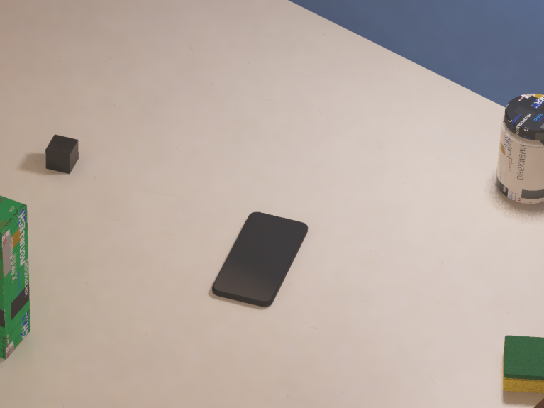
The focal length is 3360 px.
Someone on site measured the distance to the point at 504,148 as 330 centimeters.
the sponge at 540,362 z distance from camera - 312 centimeters
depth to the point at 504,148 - 330 centimeters
